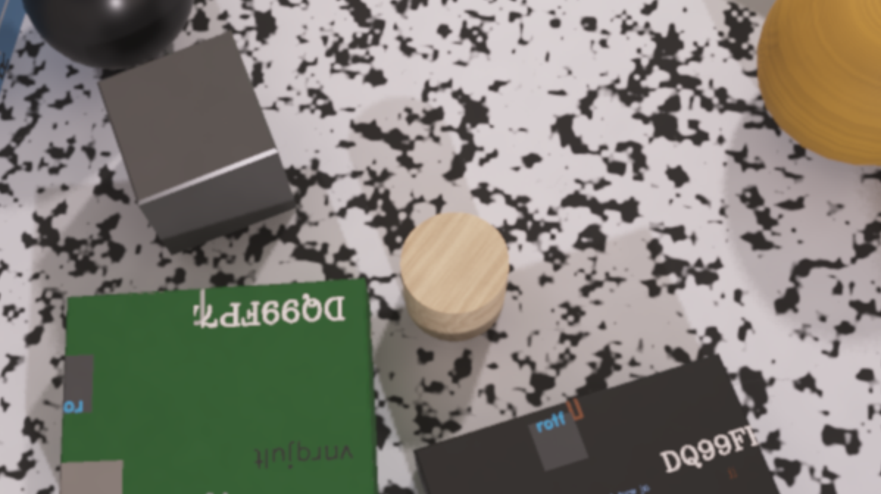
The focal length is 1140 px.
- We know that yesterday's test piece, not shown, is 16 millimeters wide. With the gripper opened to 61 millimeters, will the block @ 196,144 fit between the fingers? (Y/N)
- Y
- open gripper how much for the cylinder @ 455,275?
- About 29 millimeters
